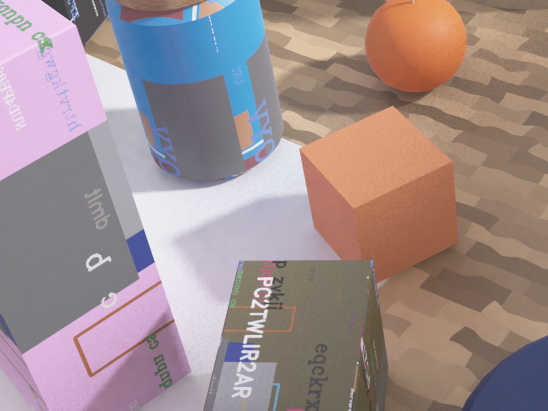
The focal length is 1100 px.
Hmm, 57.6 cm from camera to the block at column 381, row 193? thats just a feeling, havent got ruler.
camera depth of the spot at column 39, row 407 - 50 cm.
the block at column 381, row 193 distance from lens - 51.6 cm.
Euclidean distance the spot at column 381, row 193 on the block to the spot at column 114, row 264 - 13.3 cm.
